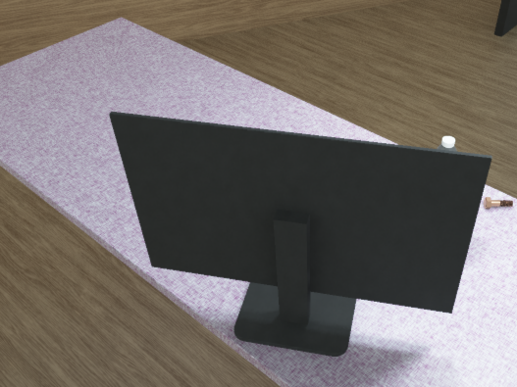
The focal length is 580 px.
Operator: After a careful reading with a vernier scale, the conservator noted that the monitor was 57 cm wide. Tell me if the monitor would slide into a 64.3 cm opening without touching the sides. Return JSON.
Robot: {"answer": true}
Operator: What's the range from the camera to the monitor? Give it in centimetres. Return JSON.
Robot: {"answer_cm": 93.4}
